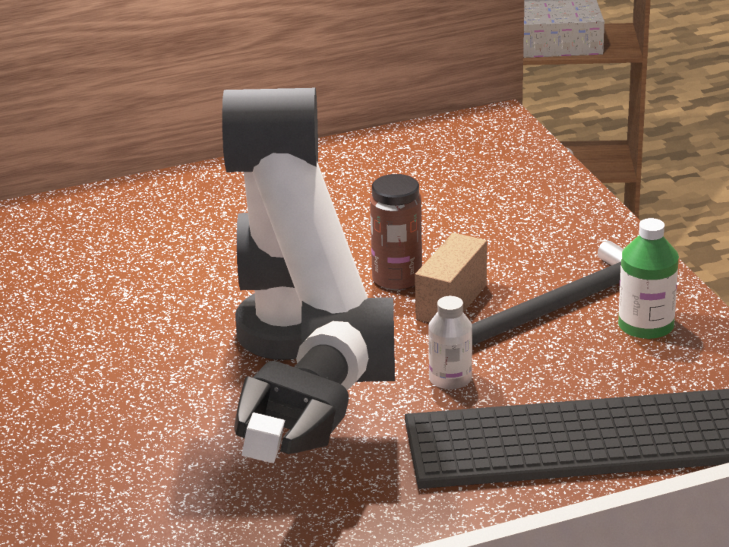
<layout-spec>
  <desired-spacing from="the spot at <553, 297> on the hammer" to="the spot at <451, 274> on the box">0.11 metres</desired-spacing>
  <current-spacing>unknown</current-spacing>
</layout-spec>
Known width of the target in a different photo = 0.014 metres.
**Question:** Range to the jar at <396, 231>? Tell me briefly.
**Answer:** 2.5 metres or so.

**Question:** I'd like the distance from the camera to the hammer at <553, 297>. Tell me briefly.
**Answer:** I'd estimate 2.49 metres.

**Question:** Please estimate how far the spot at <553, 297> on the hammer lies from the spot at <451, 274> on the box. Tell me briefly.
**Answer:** approx 0.14 metres

